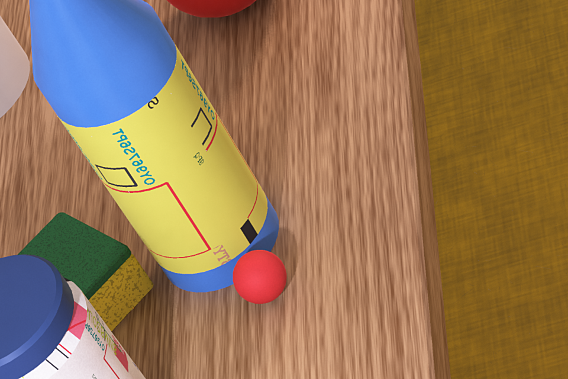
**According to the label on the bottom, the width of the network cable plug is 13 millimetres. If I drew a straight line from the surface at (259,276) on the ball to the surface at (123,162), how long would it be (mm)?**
88 millimetres

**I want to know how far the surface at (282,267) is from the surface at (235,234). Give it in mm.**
31 millimetres

